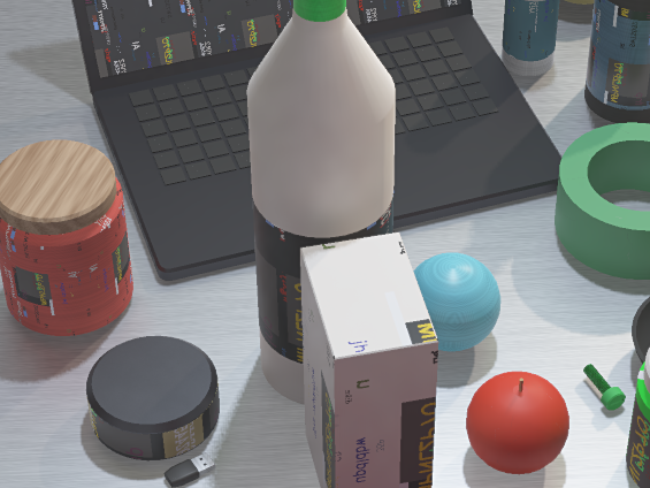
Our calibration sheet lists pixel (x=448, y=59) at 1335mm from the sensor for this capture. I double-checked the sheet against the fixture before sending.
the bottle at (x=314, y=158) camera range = 984mm
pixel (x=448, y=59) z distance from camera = 1335mm
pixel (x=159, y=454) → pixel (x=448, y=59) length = 398mm
